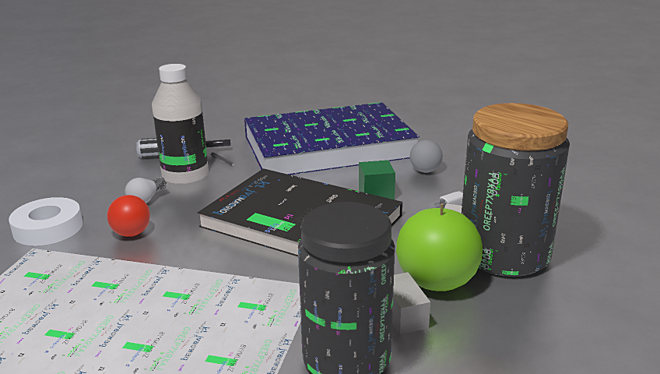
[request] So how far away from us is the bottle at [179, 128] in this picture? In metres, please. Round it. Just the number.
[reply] 0.78
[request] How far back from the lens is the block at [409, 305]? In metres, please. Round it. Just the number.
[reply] 0.54
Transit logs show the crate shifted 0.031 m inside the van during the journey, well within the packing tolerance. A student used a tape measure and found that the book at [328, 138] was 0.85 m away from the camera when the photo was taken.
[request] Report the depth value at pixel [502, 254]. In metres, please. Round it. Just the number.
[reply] 0.61
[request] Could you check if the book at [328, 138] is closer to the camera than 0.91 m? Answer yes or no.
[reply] Yes.
